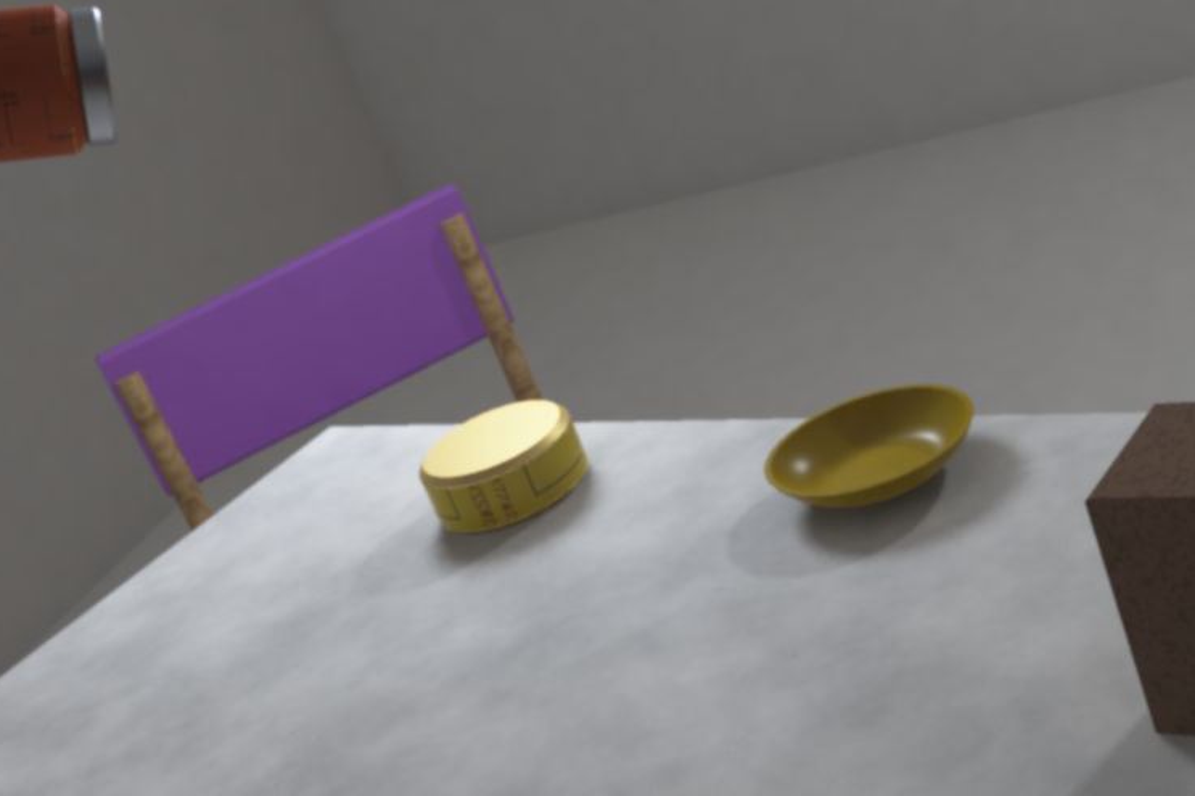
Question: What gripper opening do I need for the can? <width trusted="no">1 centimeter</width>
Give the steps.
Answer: Distance from the camera ~ 97.9 cm
Opposite edges: (432, 501), (576, 434)
Apparent span = sqrt((576 - 432)**2 + (501 - 434)**2) = 159 px
Focal length ~ 1910 px
Actual span = distance from the camera * apparent span / focal length = 97.9 * 159 / 1910 = 8.1 cm
